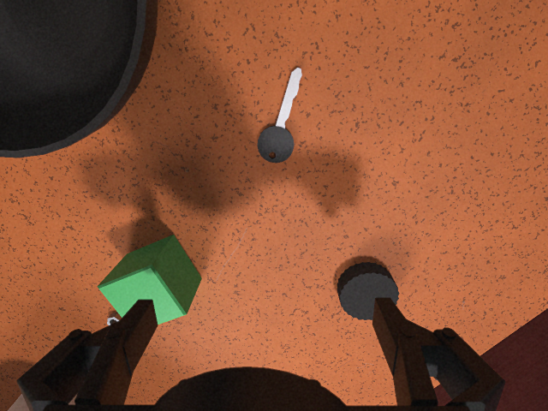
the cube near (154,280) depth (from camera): 17 centimetres
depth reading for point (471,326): 22 centimetres
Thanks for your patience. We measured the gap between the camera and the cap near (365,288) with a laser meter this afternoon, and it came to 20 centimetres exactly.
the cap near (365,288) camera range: 20 centimetres
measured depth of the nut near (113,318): 23 centimetres
